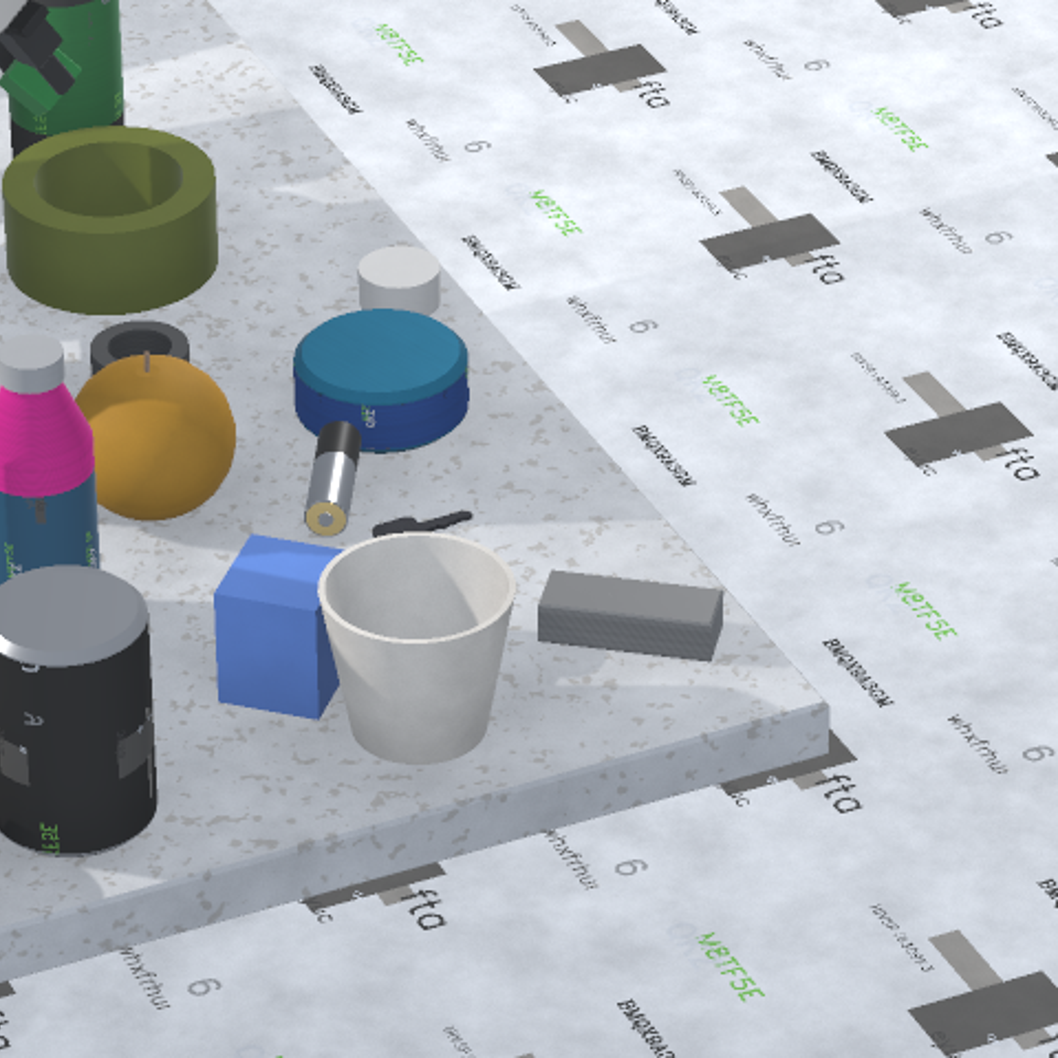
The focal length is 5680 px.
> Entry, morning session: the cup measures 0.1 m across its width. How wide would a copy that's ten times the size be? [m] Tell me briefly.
It works out to 1 meter.
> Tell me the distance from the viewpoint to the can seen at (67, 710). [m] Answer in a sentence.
The camera sees the can seen at (67, 710) at a depth of 3.22 meters.
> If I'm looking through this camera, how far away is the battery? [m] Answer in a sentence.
Along the camera's viewing axis, the battery is 3.55 meters out.
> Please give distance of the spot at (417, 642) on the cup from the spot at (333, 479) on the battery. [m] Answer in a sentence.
A string stretched from the spot at (417, 642) on the cup to the spot at (333, 479) on the battery would measure 0.3 meters.
